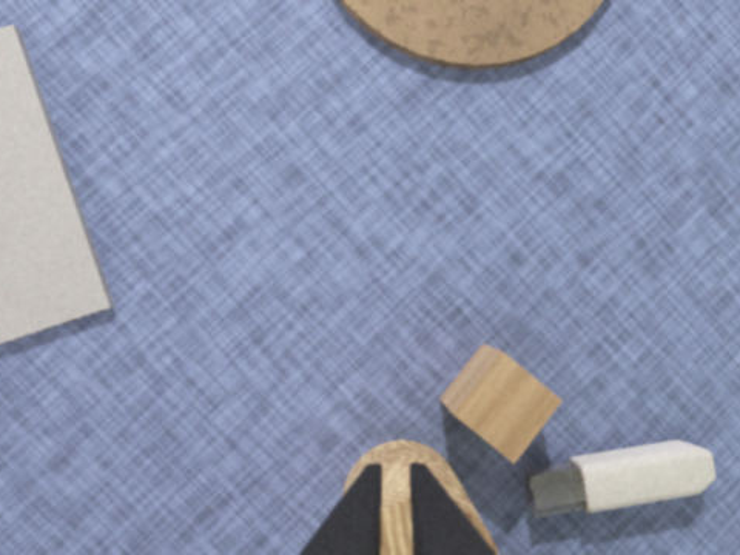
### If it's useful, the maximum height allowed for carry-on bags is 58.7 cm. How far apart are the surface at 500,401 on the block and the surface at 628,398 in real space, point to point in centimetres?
5.1 cm

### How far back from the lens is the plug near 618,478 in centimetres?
14.7 cm

